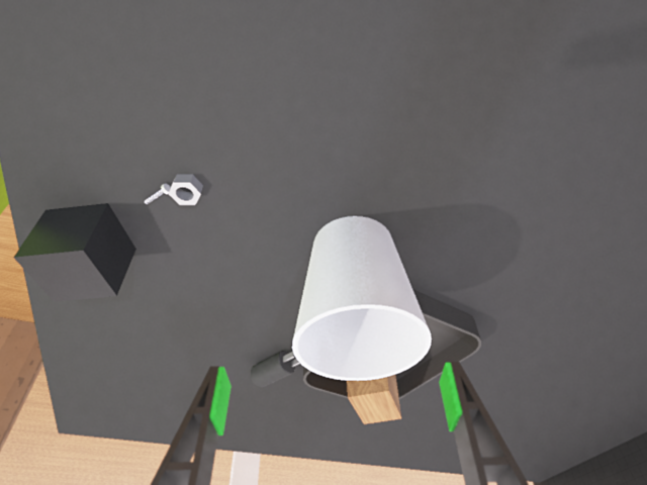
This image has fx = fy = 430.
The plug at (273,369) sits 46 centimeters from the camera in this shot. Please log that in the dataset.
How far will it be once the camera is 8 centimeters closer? 38 centimeters
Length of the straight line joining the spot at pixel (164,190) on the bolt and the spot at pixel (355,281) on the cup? roughly 15 centimeters
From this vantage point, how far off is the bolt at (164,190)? roughly 31 centimeters
